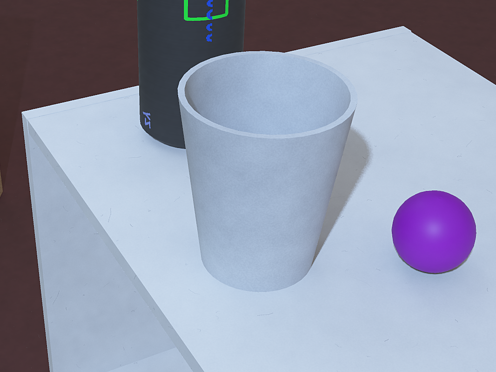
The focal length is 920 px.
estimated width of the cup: 6.9 cm.
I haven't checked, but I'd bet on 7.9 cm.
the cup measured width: 6.9 cm.
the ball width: 3.9 cm.
